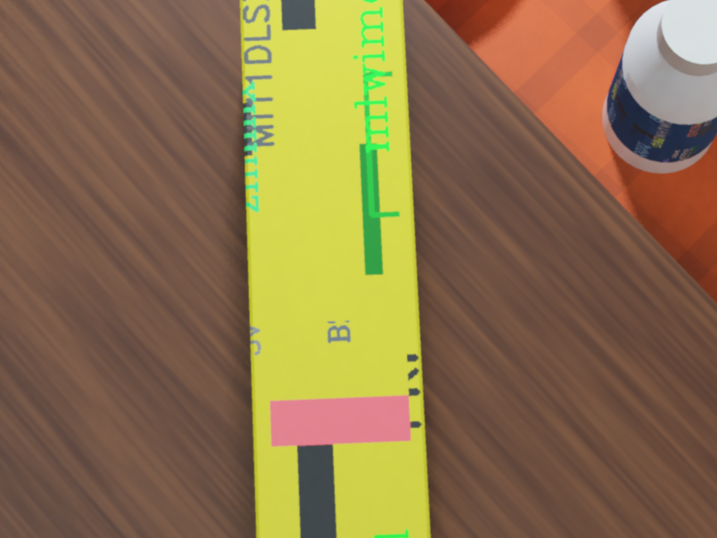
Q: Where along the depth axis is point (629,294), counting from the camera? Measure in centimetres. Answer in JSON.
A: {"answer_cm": 56.9}
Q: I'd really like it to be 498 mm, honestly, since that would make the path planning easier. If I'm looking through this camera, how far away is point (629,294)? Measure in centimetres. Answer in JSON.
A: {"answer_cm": 56.9}
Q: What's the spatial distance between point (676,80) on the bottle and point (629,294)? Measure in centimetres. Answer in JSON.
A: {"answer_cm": 20.6}
